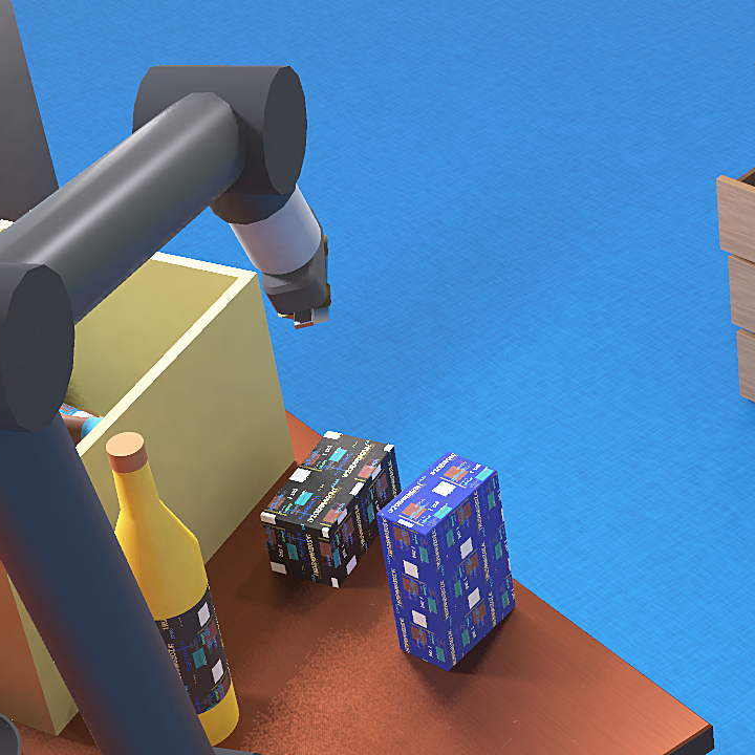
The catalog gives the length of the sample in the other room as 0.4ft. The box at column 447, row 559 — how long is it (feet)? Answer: Around 0.6ft.
